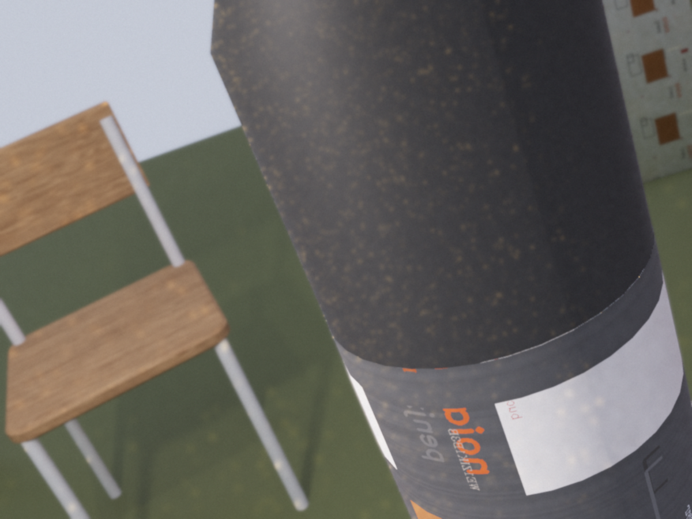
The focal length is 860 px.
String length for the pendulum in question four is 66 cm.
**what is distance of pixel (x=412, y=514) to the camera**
Depth: 24.6 cm.

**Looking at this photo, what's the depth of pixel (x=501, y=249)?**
I'd say 17.8 cm.

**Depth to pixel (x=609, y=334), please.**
Estimated at 19.4 cm.

